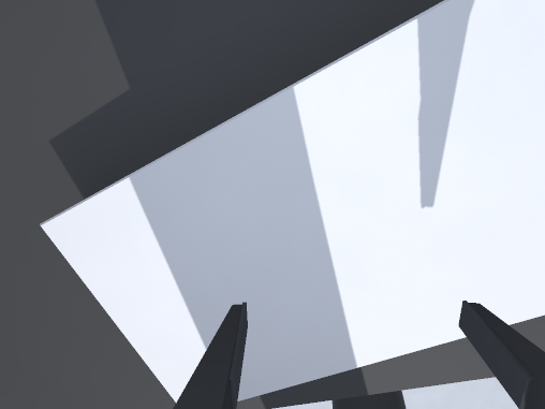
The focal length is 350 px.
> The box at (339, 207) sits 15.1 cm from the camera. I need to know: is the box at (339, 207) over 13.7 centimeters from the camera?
Yes
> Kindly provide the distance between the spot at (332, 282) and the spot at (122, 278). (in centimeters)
Roughly 10.6 centimeters
